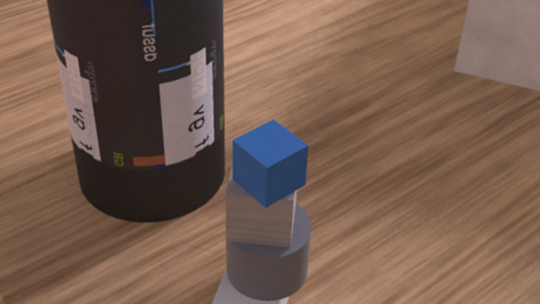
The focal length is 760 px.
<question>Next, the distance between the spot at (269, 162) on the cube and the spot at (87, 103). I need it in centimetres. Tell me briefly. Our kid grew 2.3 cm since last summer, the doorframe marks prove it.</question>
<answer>Somewhere around 12.6 cm.</answer>
